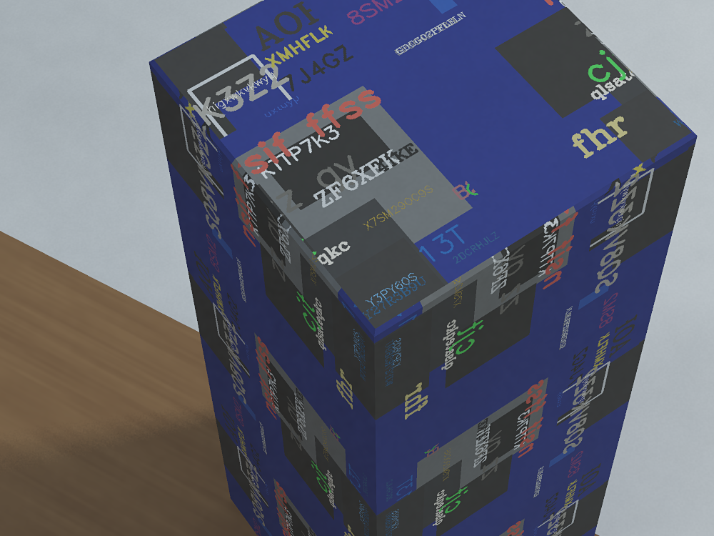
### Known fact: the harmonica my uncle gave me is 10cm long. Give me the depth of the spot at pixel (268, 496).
Approx. 43cm.

